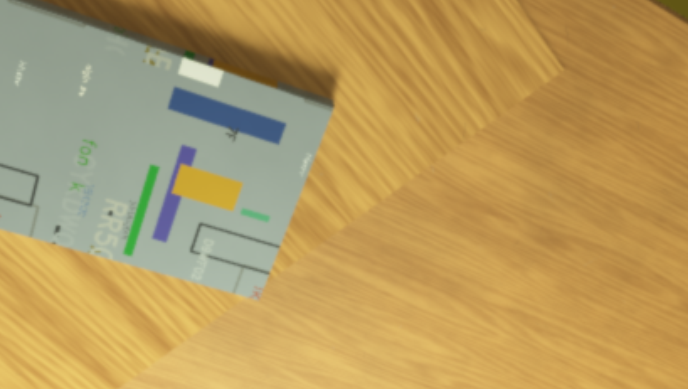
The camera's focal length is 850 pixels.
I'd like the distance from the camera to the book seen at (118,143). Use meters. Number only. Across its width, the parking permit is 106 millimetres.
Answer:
0.434
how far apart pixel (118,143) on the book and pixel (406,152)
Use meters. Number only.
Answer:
0.147
